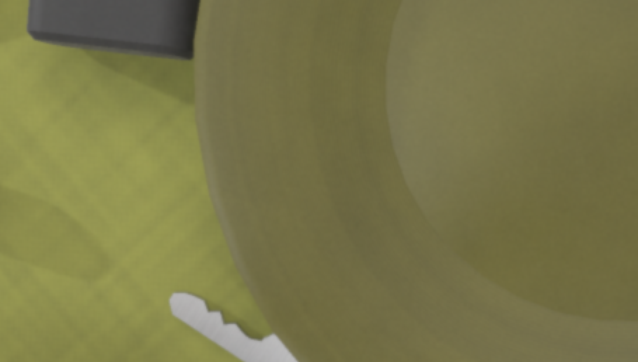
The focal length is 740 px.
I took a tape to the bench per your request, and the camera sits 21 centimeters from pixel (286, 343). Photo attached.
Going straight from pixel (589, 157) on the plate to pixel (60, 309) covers 17.5 centimeters.
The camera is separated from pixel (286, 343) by 21 centimeters.
